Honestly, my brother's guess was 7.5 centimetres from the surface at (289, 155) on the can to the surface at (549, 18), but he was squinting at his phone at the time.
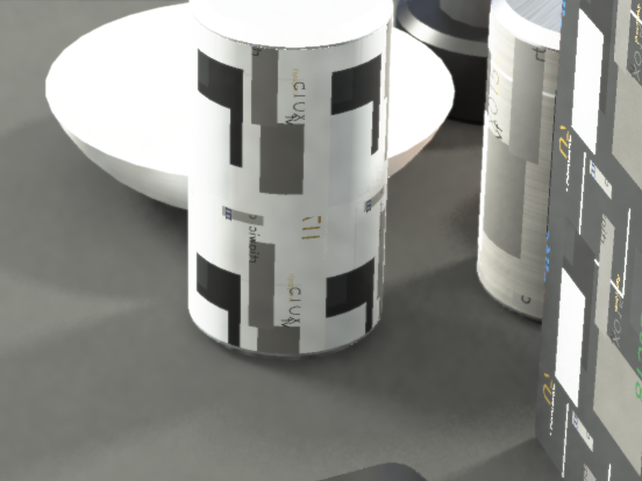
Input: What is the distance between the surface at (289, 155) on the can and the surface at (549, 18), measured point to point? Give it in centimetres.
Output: Somewhere around 9.9 centimetres.
